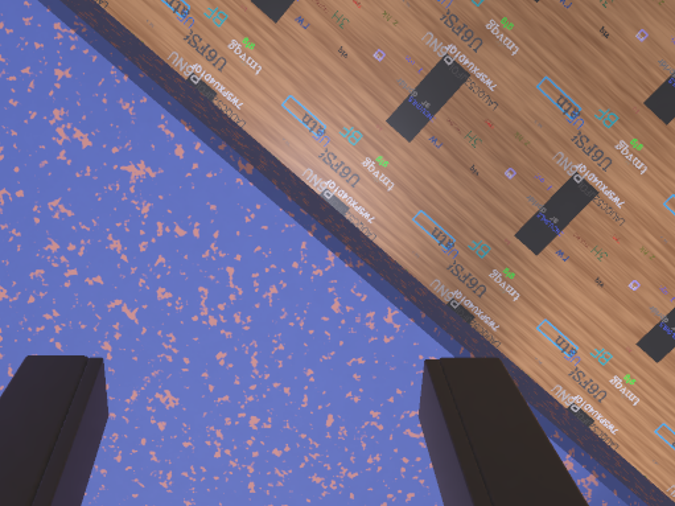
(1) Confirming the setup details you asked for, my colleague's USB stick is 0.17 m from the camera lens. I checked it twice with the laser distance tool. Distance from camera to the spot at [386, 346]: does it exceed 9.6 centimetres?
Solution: Yes.
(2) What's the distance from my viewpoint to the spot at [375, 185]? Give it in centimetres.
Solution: 89.2 centimetres.
